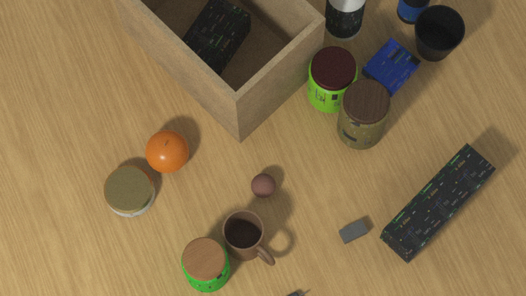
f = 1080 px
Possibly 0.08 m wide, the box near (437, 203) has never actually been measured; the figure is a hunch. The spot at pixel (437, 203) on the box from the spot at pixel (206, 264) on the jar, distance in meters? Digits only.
0.4
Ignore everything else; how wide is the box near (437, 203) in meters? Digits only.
0.07
